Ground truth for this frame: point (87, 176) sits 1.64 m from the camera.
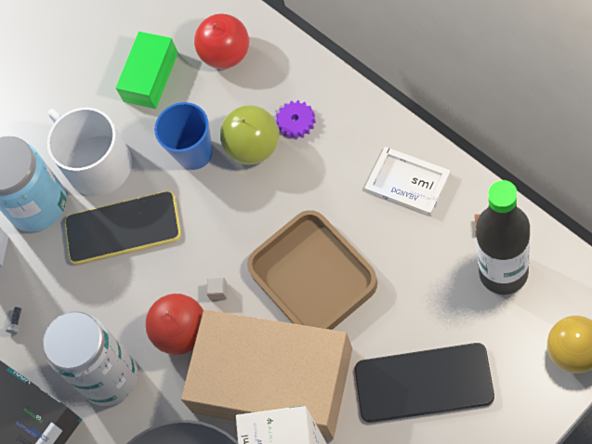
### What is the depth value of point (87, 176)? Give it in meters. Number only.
1.64

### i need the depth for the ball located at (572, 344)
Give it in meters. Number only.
1.45

